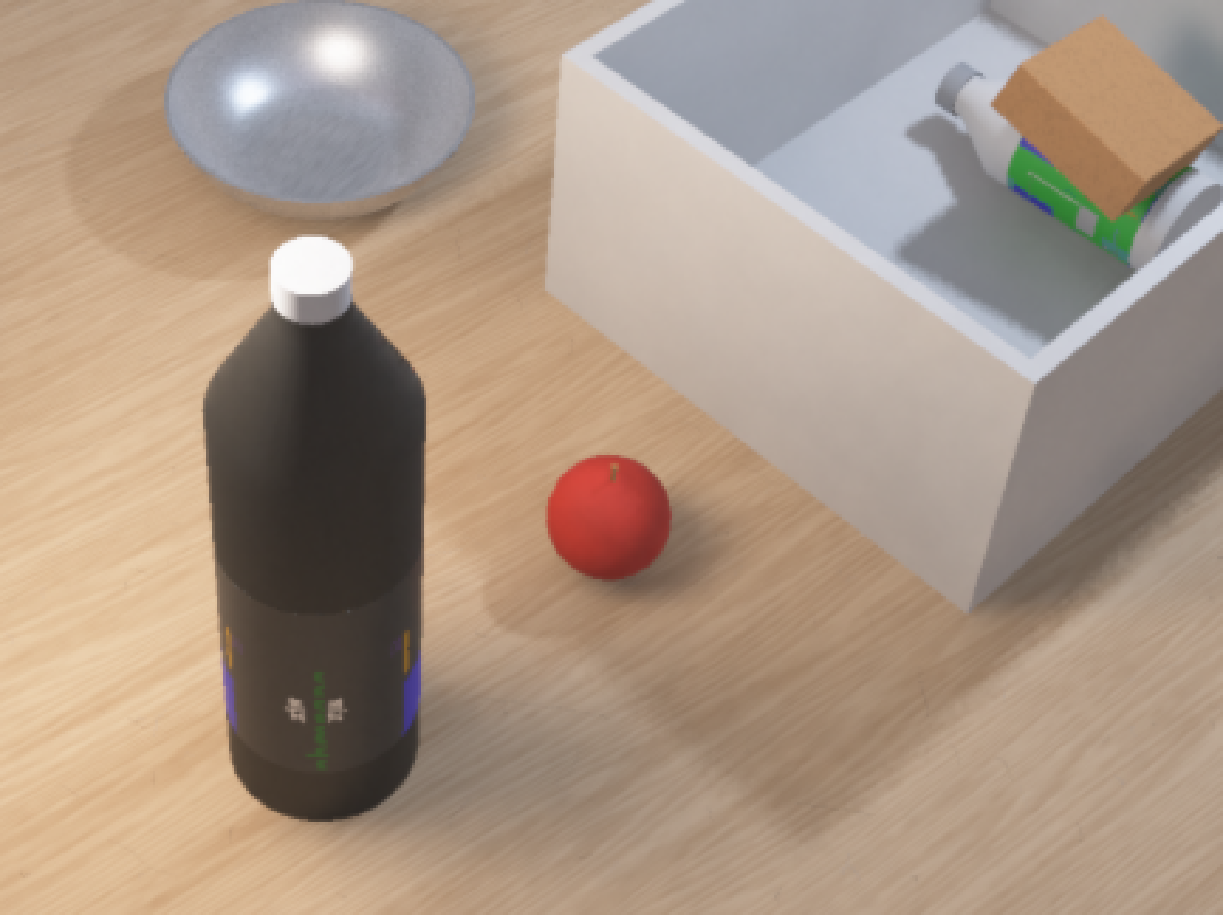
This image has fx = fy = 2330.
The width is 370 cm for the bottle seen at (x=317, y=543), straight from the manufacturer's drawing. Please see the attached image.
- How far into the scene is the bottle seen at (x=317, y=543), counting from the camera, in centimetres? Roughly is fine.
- Approximately 91 cm
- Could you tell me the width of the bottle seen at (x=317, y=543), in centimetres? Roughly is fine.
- 370 cm can't be right. It looks like about 8 cm.
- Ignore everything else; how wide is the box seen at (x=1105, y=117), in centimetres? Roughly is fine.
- Approximately 10 cm
